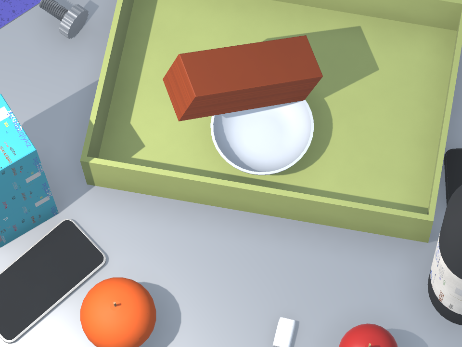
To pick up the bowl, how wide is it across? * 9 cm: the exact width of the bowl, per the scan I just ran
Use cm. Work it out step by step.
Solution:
True size ≈ 9.0 cm (as stated)
Answer: 9.0 cm
